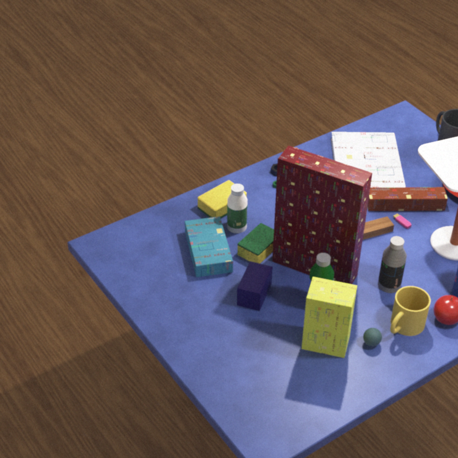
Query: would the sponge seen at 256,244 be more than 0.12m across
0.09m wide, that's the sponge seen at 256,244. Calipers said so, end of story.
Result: no
